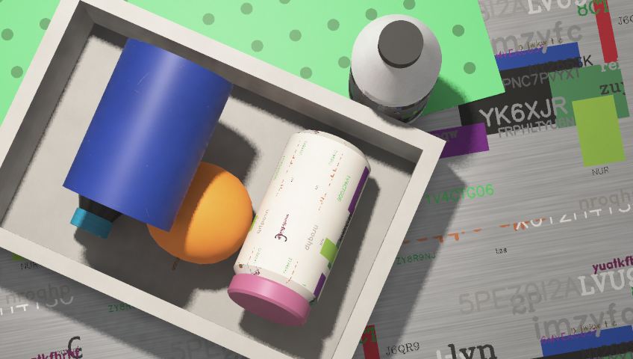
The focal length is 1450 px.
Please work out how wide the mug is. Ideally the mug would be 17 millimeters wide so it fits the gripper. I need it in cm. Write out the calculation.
Depth ≈ 99.5 cm
Endpoints: (96, 110), (202, 157)
Size in the image = √((202 - 96)² + (157 - 110)²) = 116 px
Physical size = depth × size in the image / focal length = 99.5 × 116 / 1450 = 8.0 cm
